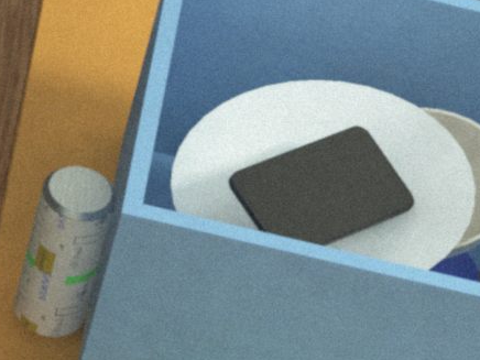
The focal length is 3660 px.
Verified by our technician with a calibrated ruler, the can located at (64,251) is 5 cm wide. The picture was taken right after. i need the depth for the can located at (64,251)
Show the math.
Real size ≈ 5.0 cm, as given
Endpoints: (29, 243), (100, 260)
Size in pixels = sqrt((100 - 29)^2 + (260 - 243)^2) = 73 px
Distance from the camera = focal length * real size / size in pixels = 3660 * 5.0 / 73 = 250.7 cm
